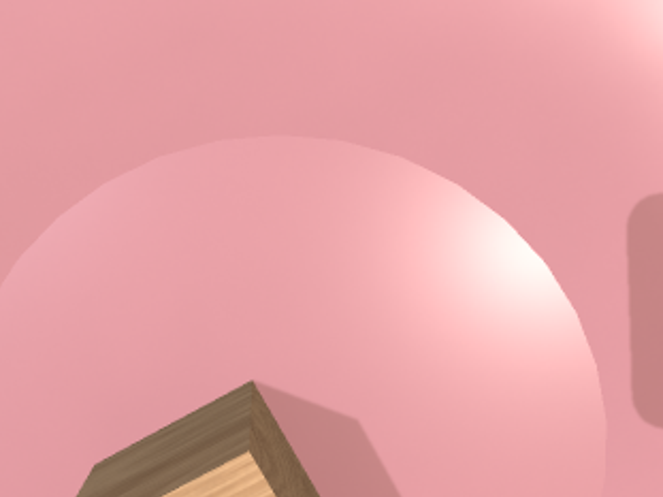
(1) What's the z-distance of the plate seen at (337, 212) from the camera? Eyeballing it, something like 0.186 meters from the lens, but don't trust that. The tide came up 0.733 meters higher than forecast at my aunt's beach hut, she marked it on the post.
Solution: 0.137 meters.
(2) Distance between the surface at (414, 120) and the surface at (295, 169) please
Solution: 0.023 meters.
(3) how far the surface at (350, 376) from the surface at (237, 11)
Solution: 0.071 meters.
